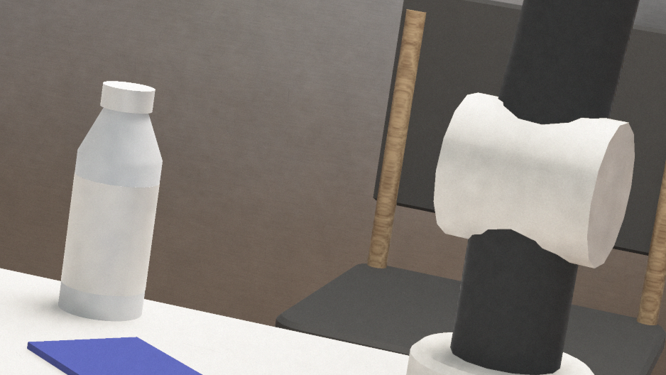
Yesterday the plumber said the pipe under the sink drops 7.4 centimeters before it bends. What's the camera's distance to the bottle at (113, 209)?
Depth: 104.9 centimeters.
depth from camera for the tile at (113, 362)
It's roughly 97 centimeters from the lens.
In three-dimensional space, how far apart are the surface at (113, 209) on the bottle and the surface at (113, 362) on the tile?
roughly 11.3 centimeters
